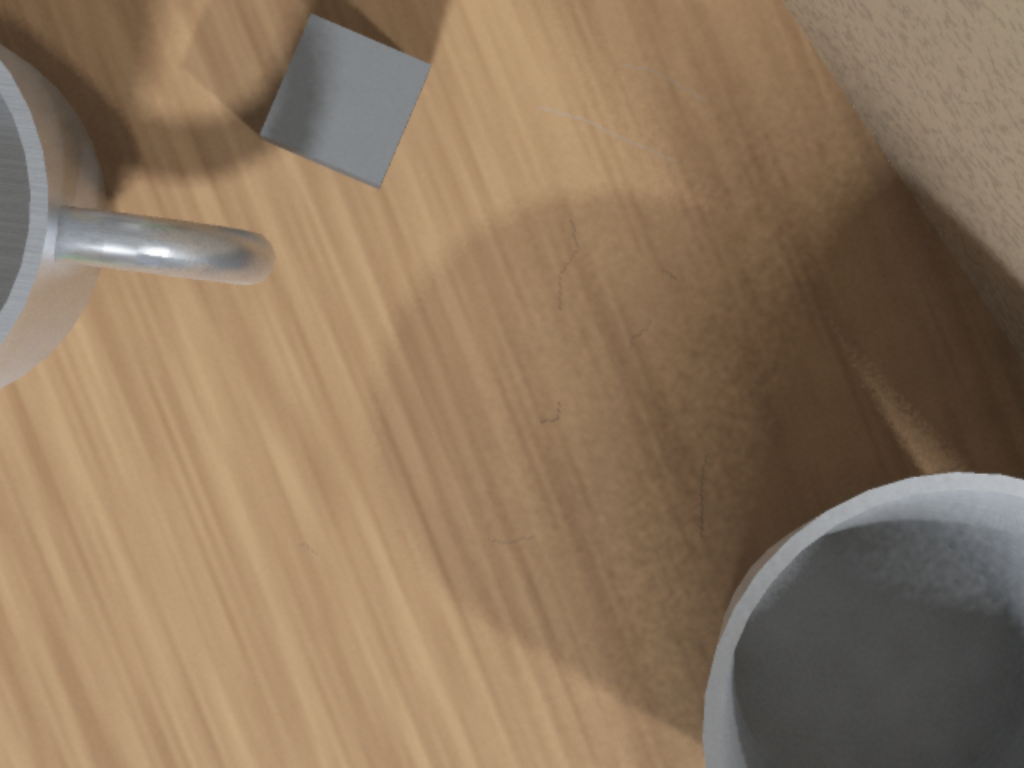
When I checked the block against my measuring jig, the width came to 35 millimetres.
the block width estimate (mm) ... 35
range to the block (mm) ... 768
